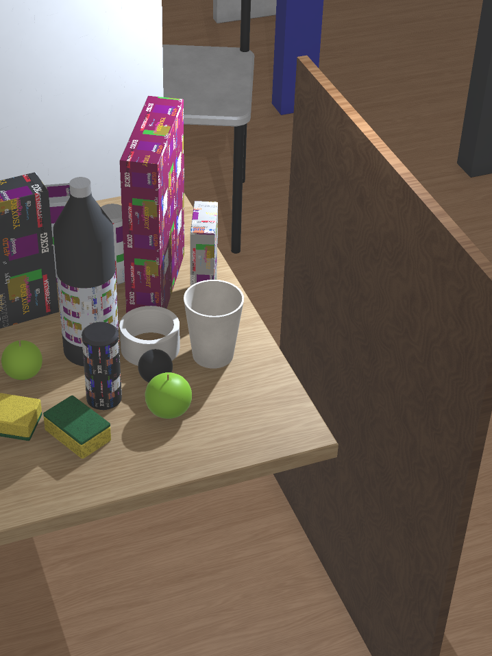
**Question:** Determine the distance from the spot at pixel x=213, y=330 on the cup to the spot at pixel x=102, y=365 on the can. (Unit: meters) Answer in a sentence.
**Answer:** The straight-line distance between the spot at pixel x=213, y=330 on the cup and the spot at pixel x=102, y=365 on the can is 0.18 m.

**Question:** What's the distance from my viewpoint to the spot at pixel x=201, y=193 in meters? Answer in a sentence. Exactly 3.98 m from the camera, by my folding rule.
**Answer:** The spot at pixel x=201, y=193 sits 3.98 m from the camera.

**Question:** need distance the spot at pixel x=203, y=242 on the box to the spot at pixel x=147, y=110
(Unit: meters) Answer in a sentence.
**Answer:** Taking depth into account, the spot at pixel x=203, y=242 on the box and the spot at pixel x=147, y=110 are 0.23 m apart.

